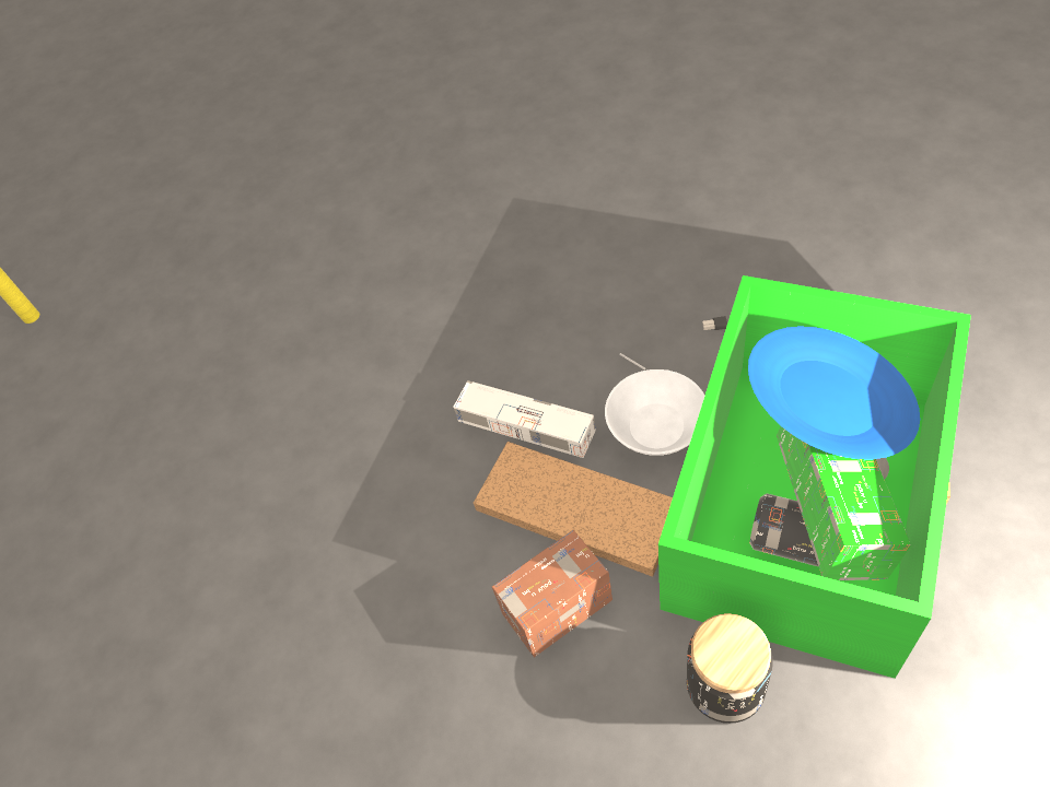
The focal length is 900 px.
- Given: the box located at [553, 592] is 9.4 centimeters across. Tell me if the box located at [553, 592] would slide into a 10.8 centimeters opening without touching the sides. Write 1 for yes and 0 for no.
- 1
